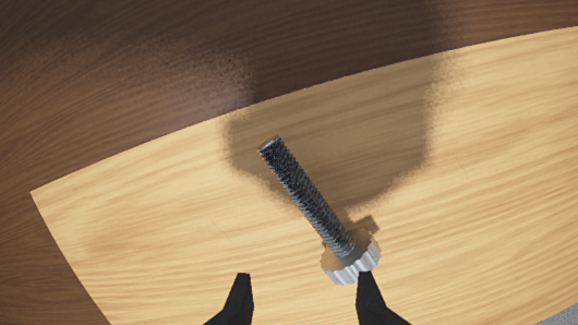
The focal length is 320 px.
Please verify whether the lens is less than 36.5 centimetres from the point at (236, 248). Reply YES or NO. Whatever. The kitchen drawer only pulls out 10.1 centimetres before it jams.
YES

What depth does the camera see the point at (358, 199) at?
It's 20.5 centimetres away.

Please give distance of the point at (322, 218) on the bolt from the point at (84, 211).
About 19.2 centimetres, straight-line.

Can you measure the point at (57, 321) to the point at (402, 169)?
Looks like 41.6 centimetres.

